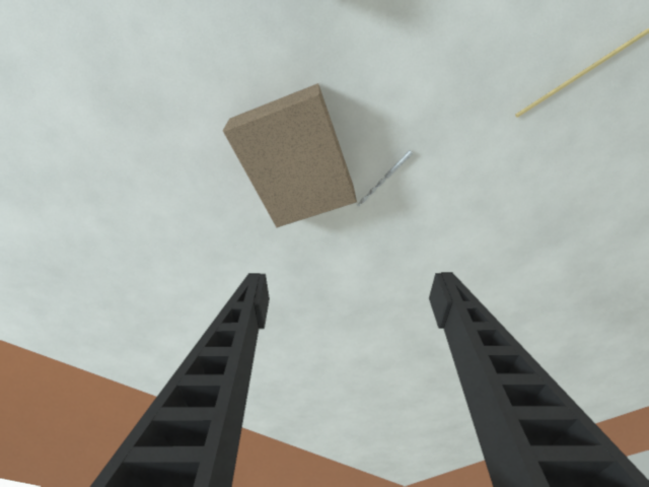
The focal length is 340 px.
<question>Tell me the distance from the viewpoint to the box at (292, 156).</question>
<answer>230 mm</answer>
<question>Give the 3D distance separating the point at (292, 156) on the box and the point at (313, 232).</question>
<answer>89 mm</answer>
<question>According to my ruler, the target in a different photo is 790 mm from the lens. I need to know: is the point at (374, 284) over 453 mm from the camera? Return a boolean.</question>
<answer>False</answer>
